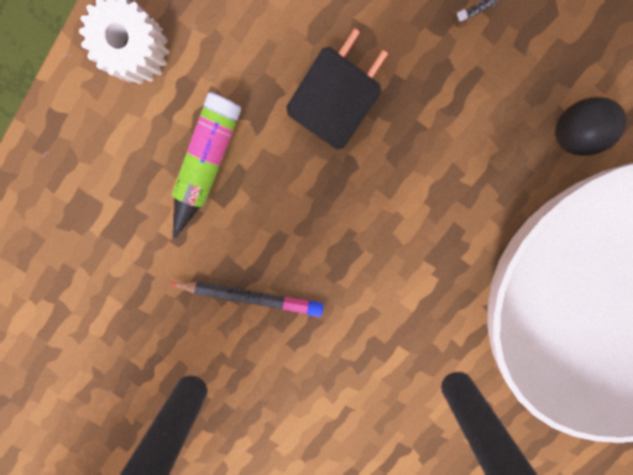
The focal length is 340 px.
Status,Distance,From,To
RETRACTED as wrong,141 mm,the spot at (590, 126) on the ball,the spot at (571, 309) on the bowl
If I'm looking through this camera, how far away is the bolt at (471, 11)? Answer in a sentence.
The camera is separated from the bolt at (471, 11) by 186 mm.
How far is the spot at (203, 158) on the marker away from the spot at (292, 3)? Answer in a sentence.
In the real scene, the spot at (203, 158) on the marker and the spot at (292, 3) are separated by 99 mm, point to point.
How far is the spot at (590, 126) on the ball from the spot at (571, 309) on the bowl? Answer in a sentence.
A straight line from the spot at (590, 126) on the ball to the spot at (571, 309) on the bowl would be 117 mm long.
